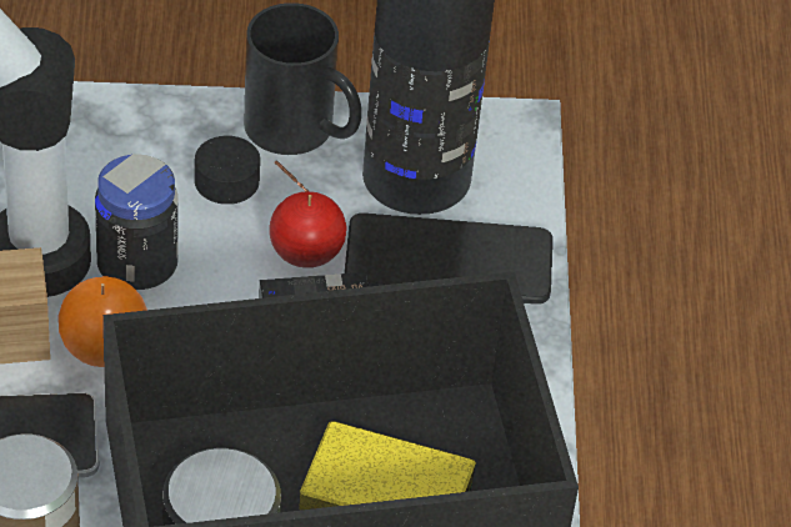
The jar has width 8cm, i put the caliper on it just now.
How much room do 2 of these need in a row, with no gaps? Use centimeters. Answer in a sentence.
It works out to 16cm.

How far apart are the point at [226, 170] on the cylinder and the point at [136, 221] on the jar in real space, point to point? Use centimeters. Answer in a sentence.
It comes to 18cm.

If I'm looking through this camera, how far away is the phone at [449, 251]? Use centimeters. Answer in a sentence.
The depth is 270cm.

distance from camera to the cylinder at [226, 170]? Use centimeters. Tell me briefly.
275cm from the camera.

